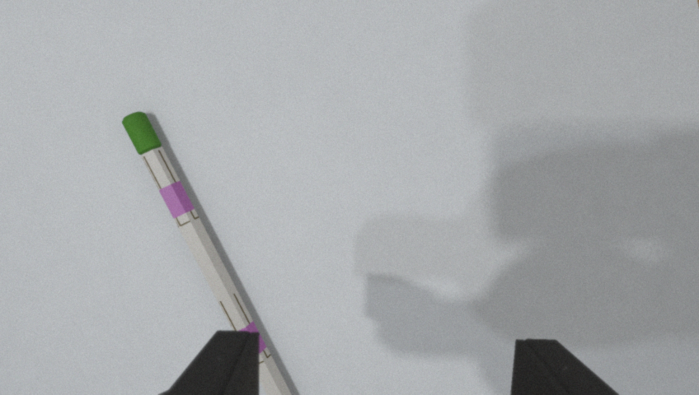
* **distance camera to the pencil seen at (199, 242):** 161mm
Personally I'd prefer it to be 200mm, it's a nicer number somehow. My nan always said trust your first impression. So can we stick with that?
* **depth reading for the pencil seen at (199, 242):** 161mm
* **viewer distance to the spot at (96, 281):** 171mm
